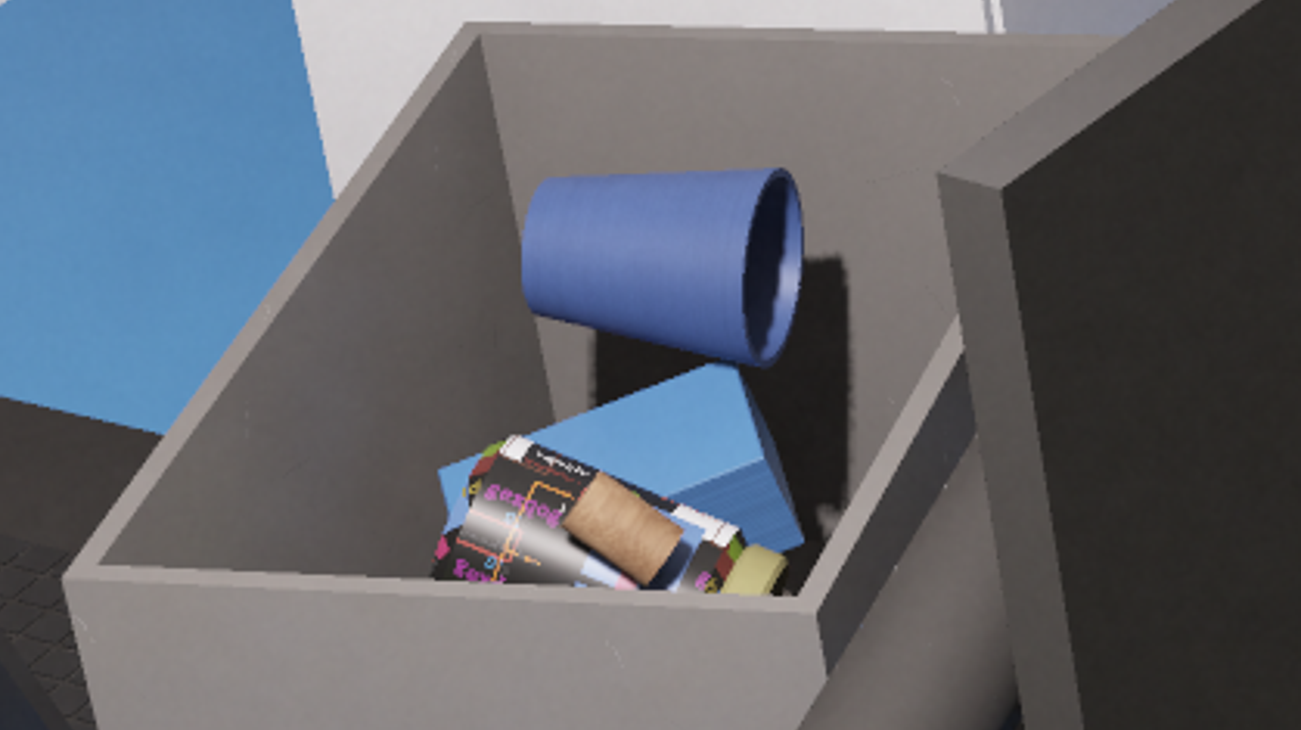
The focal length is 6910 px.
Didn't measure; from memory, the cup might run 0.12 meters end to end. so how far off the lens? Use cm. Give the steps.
Actual size ≈ 10.2 cm
Edges: (523, 267), (799, 267)
Size in the image = 799 − 523 = 276 px
Depth = focal length × actual size ÷ size in the image = 6910 × 10.2 ÷ 276 = 255.4 cm
